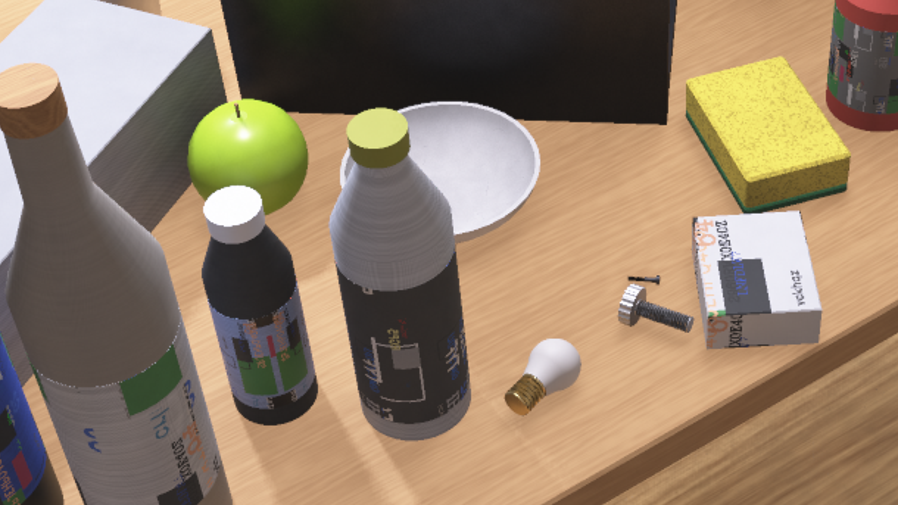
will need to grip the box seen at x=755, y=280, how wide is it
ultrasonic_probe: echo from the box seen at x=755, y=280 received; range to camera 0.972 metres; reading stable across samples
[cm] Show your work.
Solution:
Depth: about 97.2 cm (your figure)
Edge pixels: (697, 283), (813, 276)
Size in pixels = sqrt((813 - 697)^2 + (283 - 276)^2) = 116 px
Focal length: about 1710 px
True size = depth * size in pixels / focal length = 97.2 * 116 / 1710 = 6.6 cm
